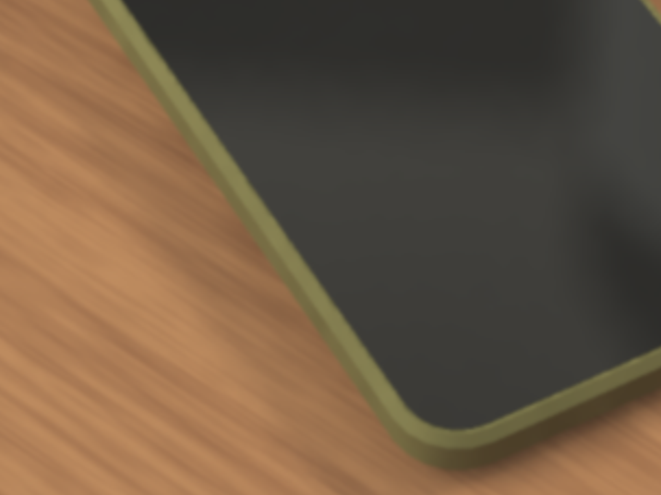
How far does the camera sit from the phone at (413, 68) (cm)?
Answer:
About 56.9 cm
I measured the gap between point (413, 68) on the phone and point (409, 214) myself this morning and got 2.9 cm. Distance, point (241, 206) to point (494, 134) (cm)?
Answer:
About 3.9 cm
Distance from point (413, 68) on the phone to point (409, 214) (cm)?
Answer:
2.9 cm
